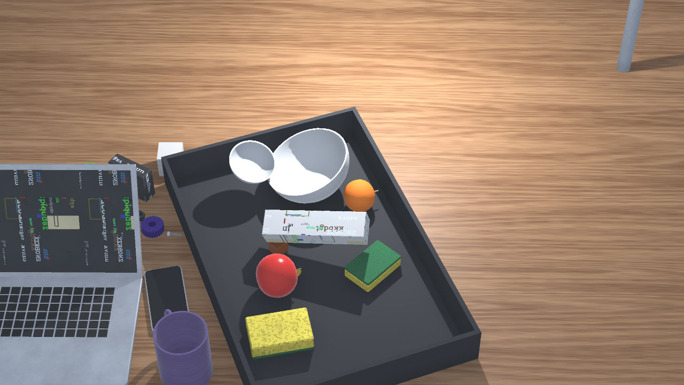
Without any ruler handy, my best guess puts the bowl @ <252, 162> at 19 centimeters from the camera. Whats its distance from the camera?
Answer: Close to 250 centimeters.
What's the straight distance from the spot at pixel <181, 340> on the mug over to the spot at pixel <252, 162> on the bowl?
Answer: Estimated: 42 centimeters.
